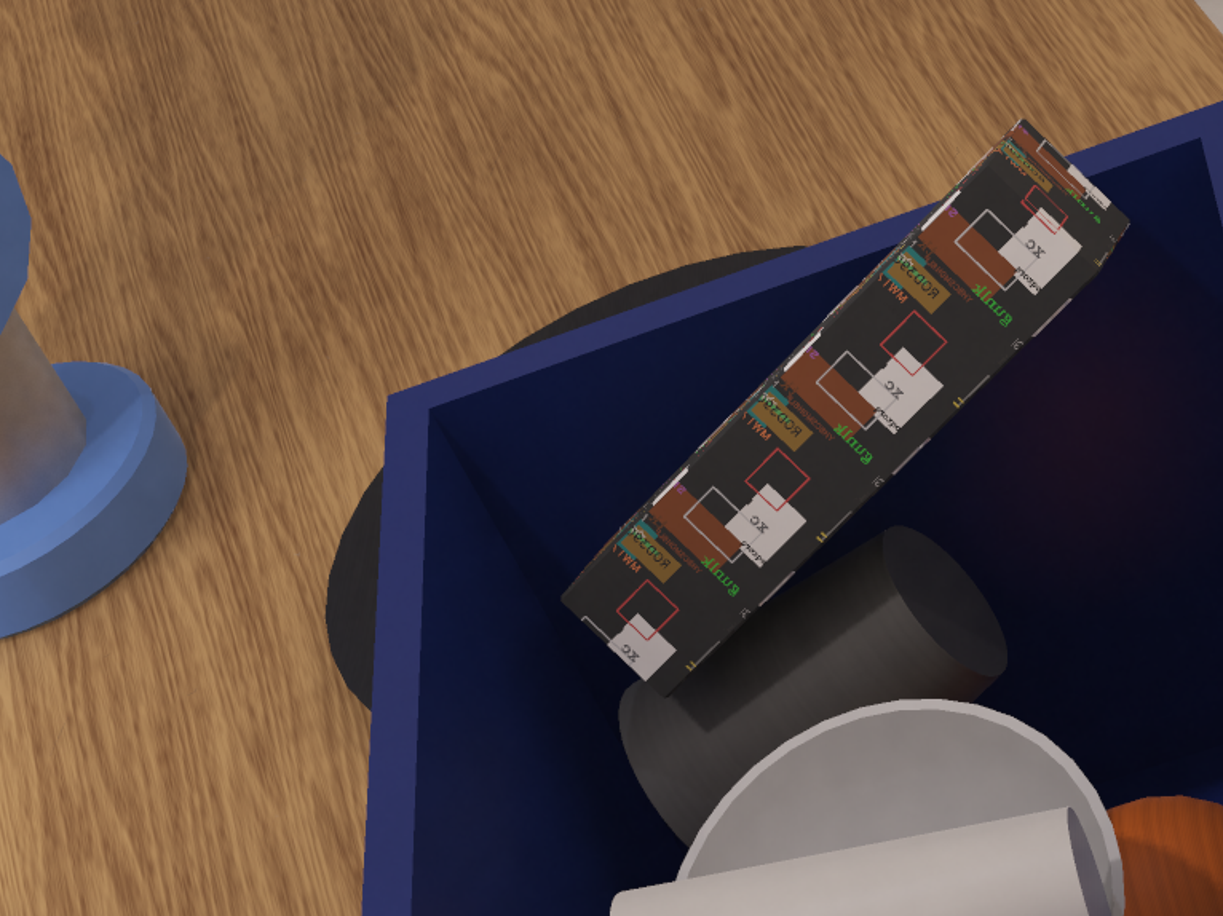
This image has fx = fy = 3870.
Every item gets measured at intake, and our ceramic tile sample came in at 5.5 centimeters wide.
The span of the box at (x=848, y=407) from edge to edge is 4.2 centimeters.
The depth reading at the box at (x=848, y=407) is 103.8 centimeters.
